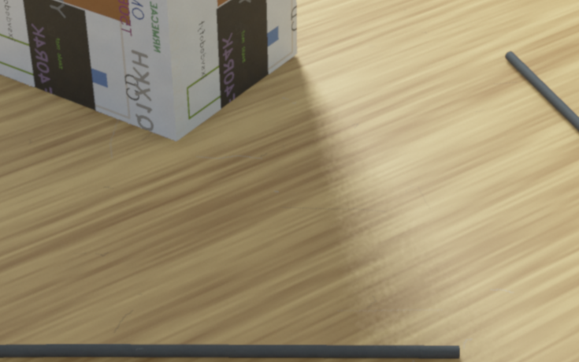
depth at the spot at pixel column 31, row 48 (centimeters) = 40.7
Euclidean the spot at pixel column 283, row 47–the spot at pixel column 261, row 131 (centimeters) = 3.9
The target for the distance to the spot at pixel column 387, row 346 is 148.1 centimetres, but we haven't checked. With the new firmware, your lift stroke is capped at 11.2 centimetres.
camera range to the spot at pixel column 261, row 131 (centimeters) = 39.5
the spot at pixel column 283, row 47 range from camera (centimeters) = 42.3
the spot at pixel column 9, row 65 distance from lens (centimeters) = 41.7
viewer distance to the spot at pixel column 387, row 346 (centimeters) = 31.3
